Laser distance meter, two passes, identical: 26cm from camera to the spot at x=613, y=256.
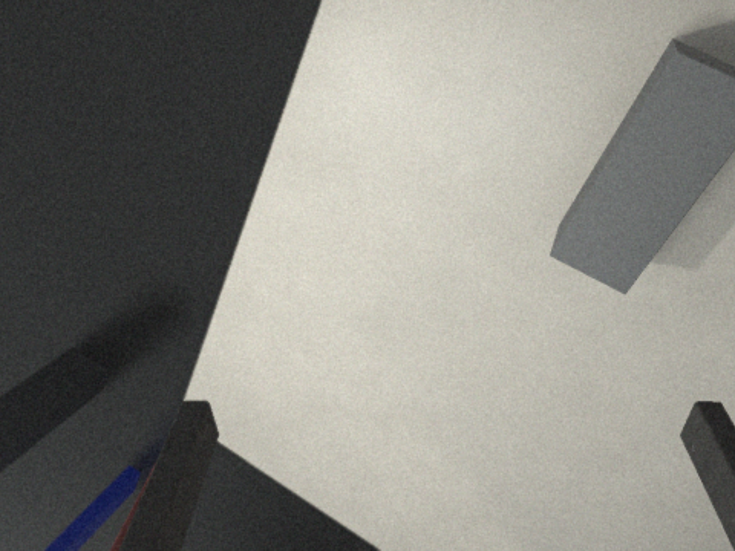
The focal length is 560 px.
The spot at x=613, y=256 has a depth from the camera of 26cm.
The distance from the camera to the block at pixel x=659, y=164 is 23cm.
